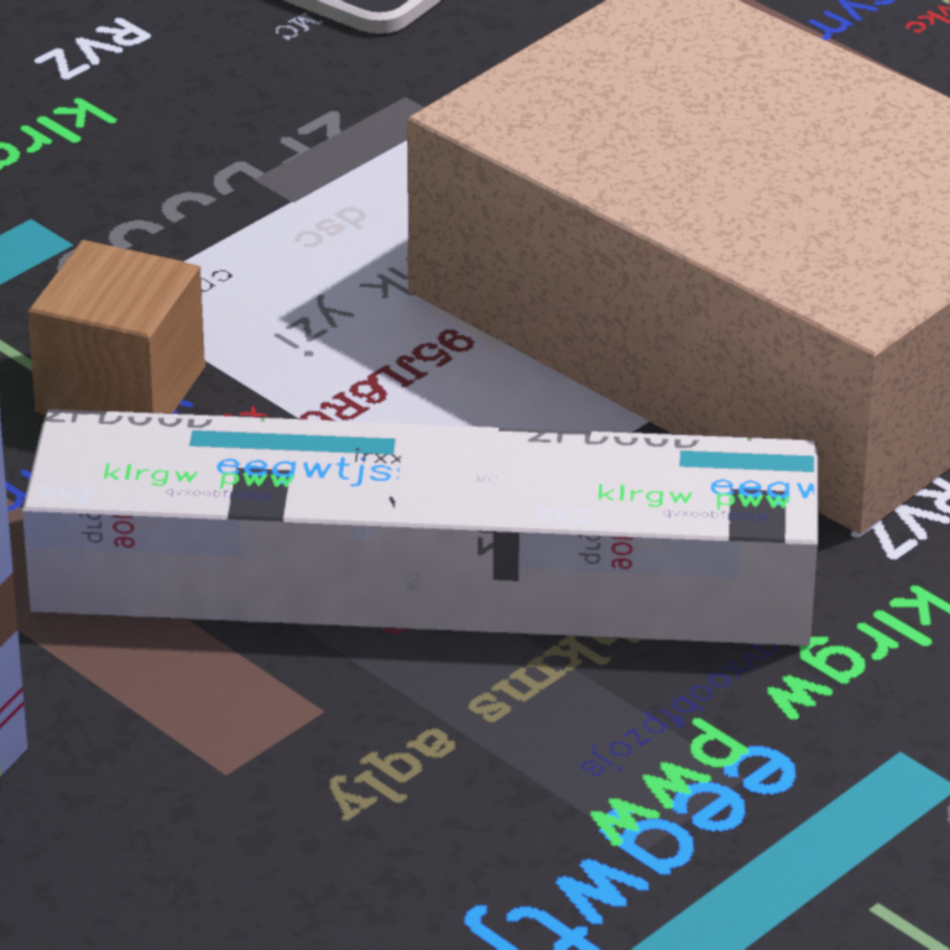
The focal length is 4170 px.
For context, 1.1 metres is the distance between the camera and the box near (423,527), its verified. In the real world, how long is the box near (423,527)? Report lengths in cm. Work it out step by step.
Distance ~ 110.0 cm (your figure)
Edges: (22, 510), (817, 543)
Size in the image = sqrt((817 - 22)**2 + (543 - 510)**2) = 796 px
Real size = distance * size in the image / focal length = 110.0 * 796 / 4170 = 21.0 cm
